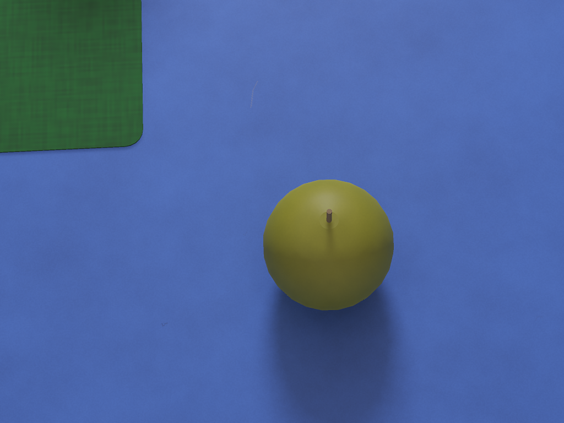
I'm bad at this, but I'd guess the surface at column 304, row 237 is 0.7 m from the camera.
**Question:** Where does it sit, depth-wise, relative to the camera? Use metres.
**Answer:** approx. 0.783m

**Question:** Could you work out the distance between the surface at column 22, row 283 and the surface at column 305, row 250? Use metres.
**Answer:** approx. 0.151m

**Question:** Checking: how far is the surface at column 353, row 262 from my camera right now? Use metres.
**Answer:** approx. 0.782m

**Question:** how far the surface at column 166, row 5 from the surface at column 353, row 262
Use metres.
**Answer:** approx. 0.203m

